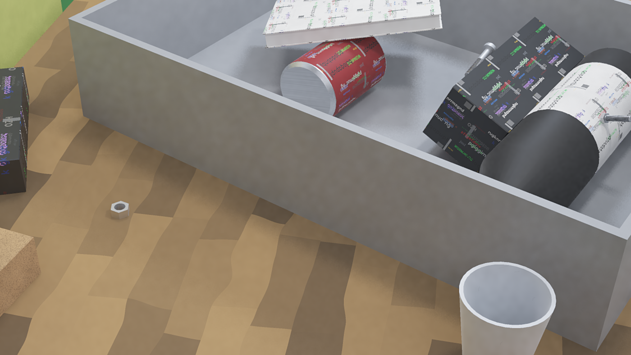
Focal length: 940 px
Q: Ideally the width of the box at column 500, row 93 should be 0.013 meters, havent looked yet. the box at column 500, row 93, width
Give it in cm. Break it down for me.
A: Depth ≈ 94.1 cm
Edges: (475, 67), (526, 115)
Apparent span = √((526 - 475)² + (115 - 67)²) = 70 px
Actual span = depth · apparent span / focal length = 94.1 · 70 / 940 = 7.0 cm
